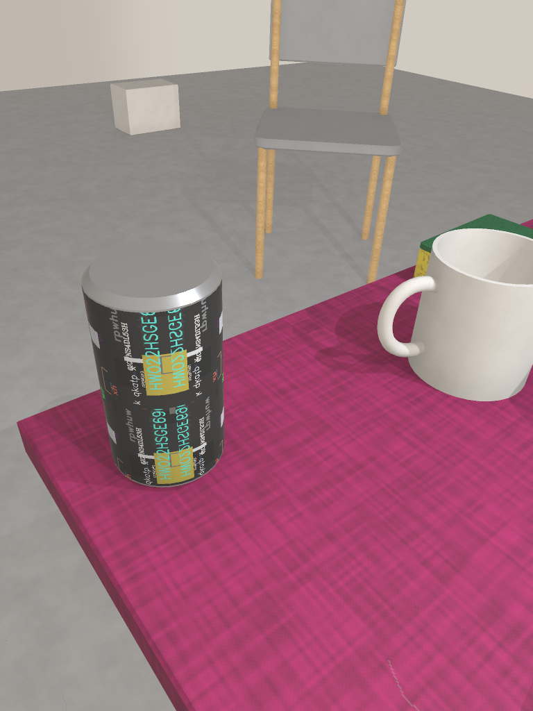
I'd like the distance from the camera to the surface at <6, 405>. Approximately 134.4 centimeters.
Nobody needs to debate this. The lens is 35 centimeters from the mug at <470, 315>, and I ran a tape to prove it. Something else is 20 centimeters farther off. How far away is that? 55 centimeters.
